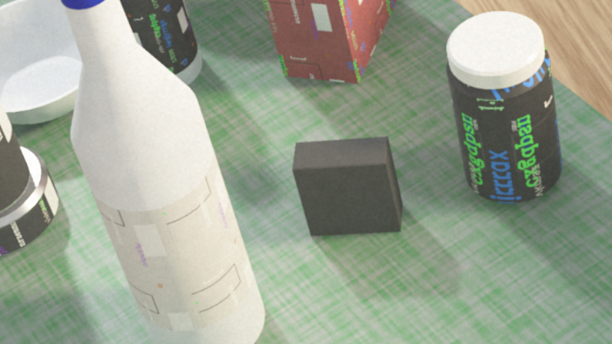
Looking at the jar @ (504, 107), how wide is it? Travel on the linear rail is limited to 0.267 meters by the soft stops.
0.063 meters
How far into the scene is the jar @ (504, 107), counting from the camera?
1.017 meters
